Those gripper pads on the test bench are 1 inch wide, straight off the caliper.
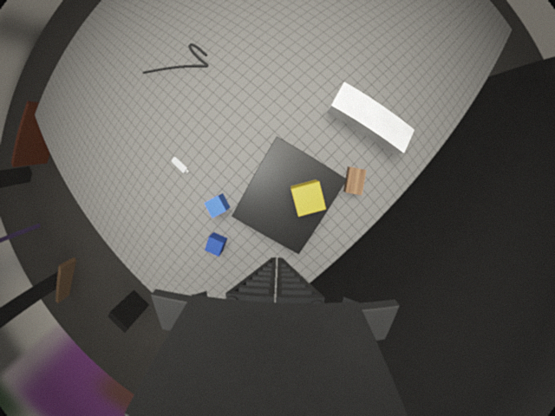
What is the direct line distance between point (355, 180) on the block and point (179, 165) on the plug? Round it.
It comes to 13 inches.

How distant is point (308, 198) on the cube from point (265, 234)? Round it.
I'd say 4 inches.

